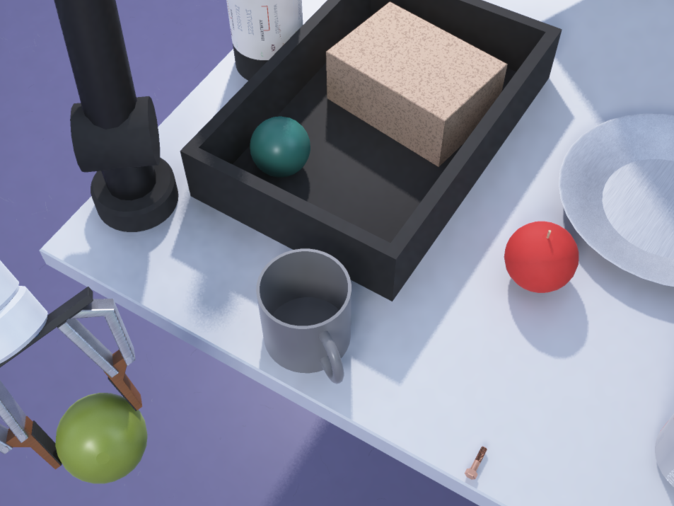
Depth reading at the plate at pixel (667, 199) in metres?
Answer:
Somewhere near 0.923 meters.
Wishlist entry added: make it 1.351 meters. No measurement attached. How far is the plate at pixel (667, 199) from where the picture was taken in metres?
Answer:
Maybe 0.923 meters.
